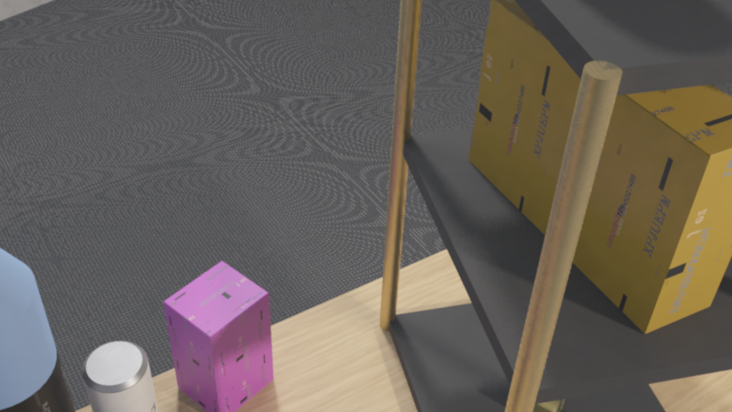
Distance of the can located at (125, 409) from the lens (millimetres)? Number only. 675
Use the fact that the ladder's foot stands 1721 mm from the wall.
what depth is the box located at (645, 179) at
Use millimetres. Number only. 526
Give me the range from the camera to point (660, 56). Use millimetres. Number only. 391
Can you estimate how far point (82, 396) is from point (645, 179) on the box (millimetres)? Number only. 1628
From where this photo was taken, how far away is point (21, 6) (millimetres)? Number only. 3224
